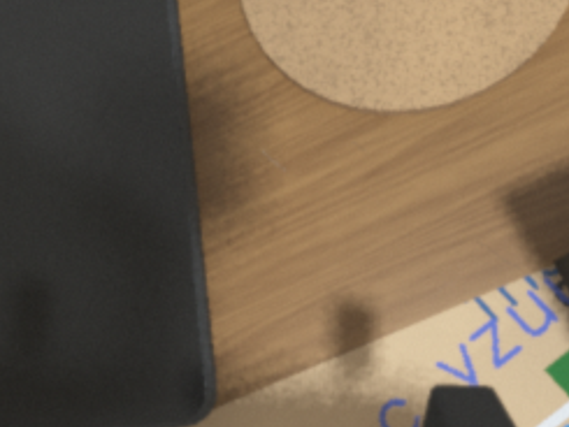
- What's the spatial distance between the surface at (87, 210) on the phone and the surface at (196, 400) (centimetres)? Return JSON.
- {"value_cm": 6.4}
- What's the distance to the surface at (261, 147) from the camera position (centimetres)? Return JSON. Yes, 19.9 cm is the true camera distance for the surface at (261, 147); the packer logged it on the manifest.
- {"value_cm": 19.9}
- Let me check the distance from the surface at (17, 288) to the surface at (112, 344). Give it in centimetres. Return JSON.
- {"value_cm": 3.5}
